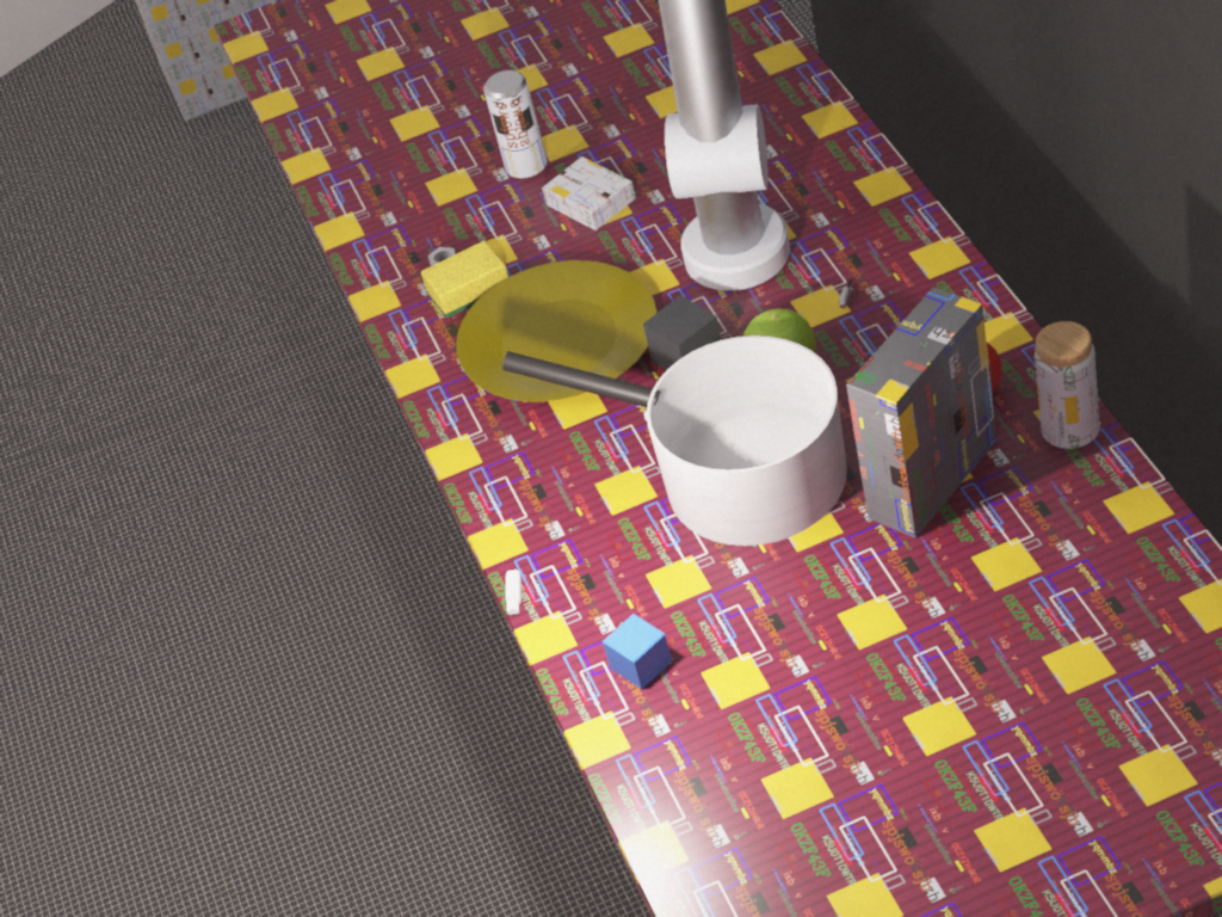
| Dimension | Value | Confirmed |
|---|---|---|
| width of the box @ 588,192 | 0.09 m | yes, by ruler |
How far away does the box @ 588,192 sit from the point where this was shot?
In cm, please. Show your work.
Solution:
Actual size = 9.0 cm (given)
Edges: (557, 176), (621, 210)
Apparent size = sqrt((621 - 557)^2 + (210 - 176)^2) = 72 px
Focal length ≈ 2510 px
Distance = focal length * actual size / apparent size = 2510 * 9.0 / 72 = 313.8 cm
